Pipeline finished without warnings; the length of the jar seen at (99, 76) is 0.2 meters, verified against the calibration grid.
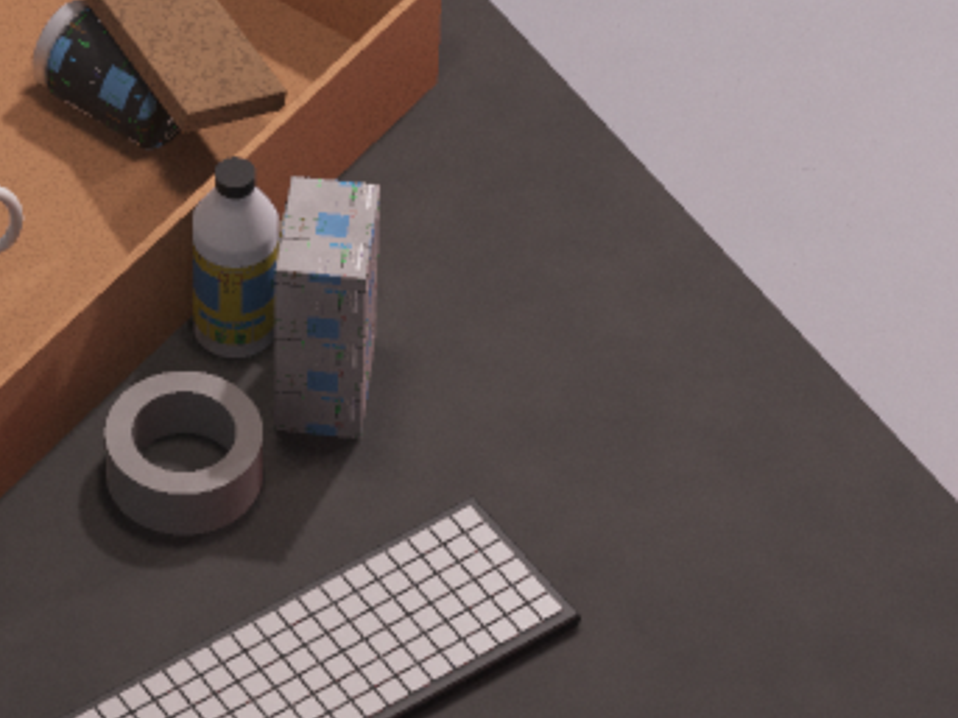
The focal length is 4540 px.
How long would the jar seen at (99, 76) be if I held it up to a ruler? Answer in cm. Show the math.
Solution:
Real span = 20.0 cm, as given
Answer: 20.0 cm
